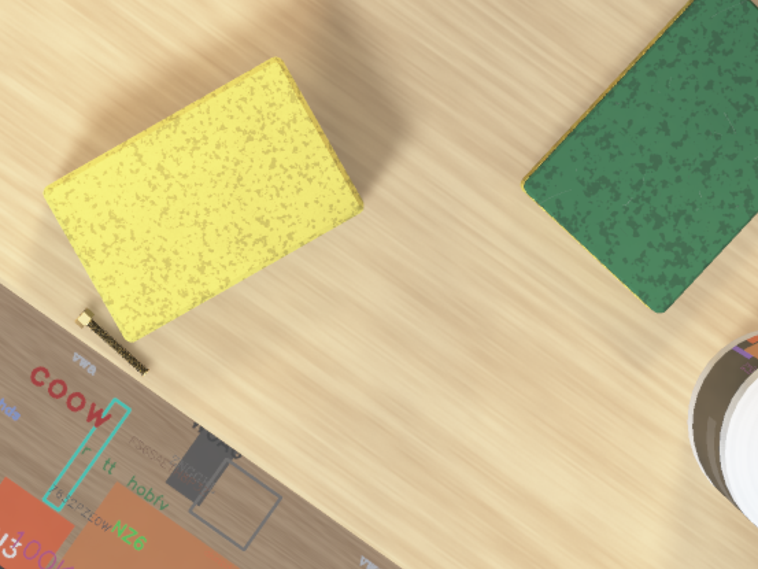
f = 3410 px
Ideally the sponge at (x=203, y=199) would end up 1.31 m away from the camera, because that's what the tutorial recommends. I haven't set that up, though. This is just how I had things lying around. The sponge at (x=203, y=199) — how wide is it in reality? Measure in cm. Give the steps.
Depth ≈ 122.5 cm
Endpoints: (160, 122), (247, 276)
Apparent size = sqrt((247 - 160)^2 + (276 - 122)^2) = 177 px
Real size = depth * apparent size / focal length = 122.5 * 177 / 3410 = 6.4 cm
